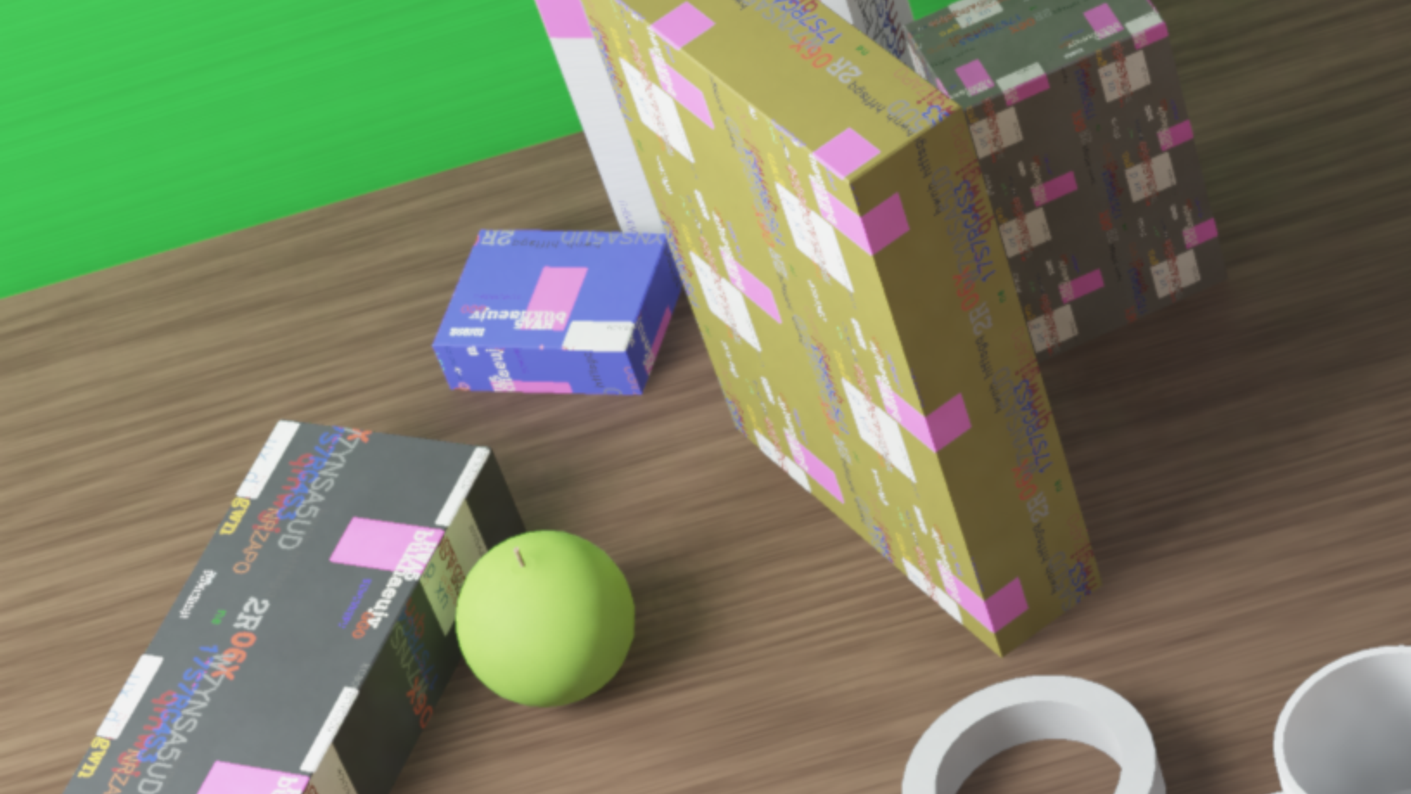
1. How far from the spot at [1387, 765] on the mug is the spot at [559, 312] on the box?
0.47 m
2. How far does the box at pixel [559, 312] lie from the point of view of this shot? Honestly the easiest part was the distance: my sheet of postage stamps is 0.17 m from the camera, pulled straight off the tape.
2.11 m
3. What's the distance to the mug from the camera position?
1.84 m
